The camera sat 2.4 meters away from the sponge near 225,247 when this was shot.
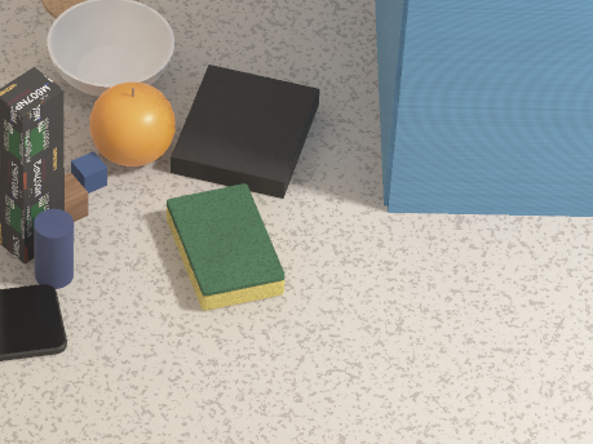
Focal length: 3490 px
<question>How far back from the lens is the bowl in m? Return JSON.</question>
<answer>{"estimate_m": 2.56}</answer>
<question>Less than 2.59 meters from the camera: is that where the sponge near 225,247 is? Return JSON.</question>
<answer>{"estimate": true}</answer>
